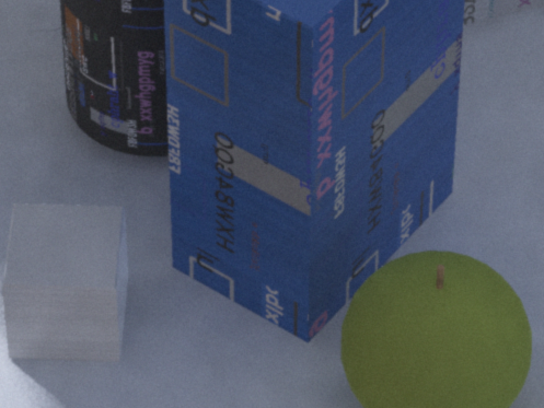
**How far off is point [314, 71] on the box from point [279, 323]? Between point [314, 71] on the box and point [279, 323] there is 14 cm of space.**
14 cm

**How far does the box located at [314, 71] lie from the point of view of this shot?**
approx. 105.9 cm

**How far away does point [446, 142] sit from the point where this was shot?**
approx. 118.6 cm

